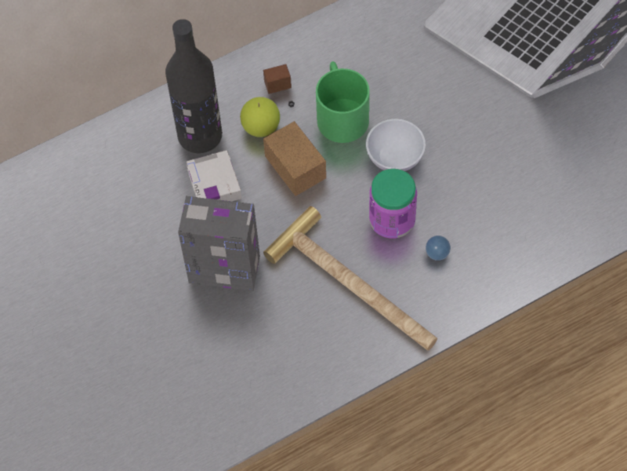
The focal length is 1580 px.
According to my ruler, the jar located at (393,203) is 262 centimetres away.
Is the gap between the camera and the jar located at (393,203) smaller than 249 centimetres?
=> no
